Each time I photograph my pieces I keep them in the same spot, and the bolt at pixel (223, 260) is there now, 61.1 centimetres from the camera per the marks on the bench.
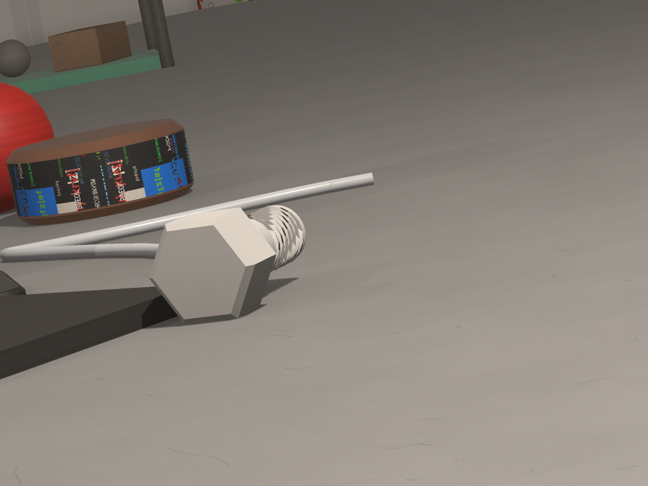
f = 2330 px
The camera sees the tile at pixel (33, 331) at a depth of 61.3 centimetres.
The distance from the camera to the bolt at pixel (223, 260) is 61.1 centimetres.
